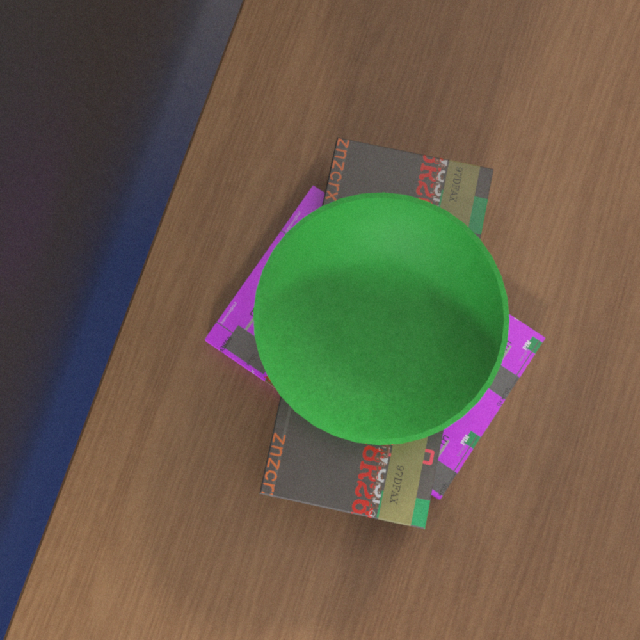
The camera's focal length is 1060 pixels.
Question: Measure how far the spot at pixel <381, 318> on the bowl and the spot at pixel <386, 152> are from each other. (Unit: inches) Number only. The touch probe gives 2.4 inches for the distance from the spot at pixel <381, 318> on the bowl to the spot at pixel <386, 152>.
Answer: 2.4

